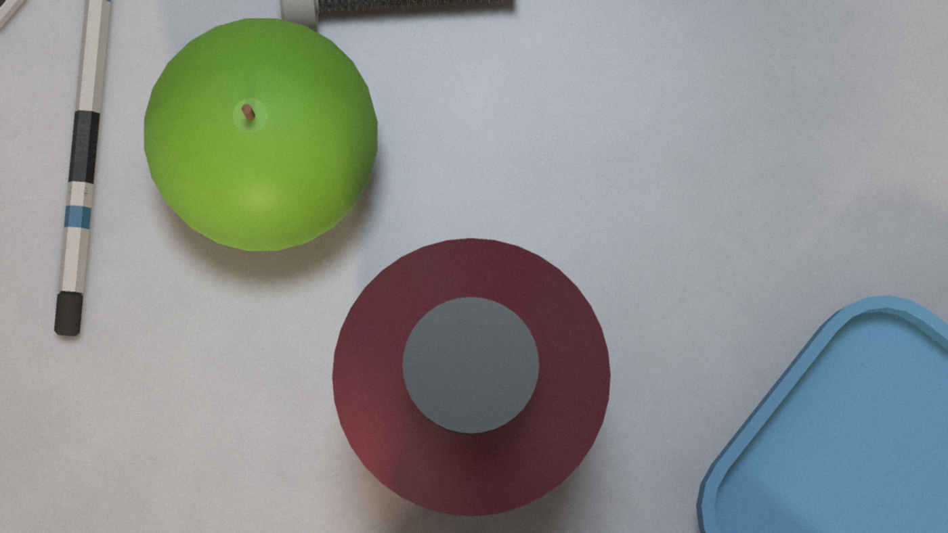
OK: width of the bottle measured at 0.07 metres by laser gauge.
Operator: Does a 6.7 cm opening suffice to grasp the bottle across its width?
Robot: no
